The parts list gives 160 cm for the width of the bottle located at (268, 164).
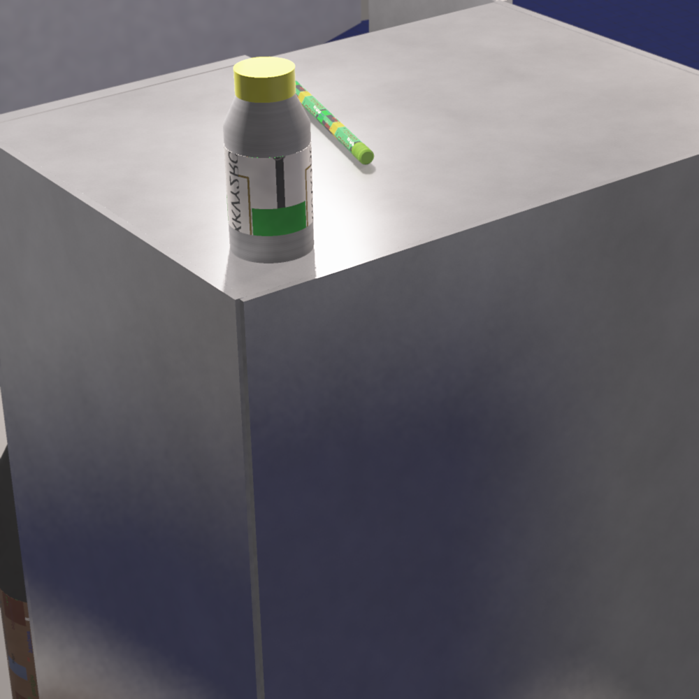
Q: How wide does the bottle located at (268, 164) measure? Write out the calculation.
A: 160 cm can't be right, so I'll go by the picture.
Distance from the camera ≈ 90.1 cm
Edges: (224, 162), (311, 158)
Size in the image = √((311 − 224)² + (162 − 158)²) = 87 px
Focal length ≈ 1820 px
Real size = distance from the camera × size in the image / focal length = 90.1 × 87 / 1820 = 4.3 cm
